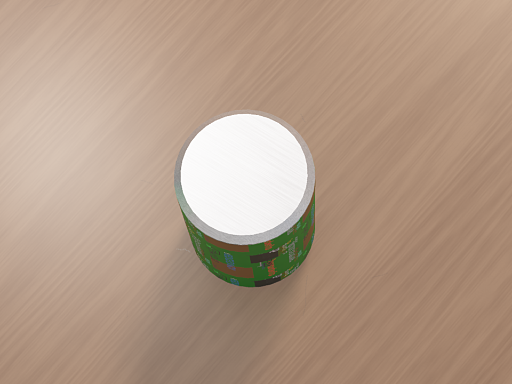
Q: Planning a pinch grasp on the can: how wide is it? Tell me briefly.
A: Edge to edge, the can spans 72 mm.
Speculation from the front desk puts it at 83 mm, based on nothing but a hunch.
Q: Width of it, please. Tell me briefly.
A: Edge to edge, the can spans 72 mm.
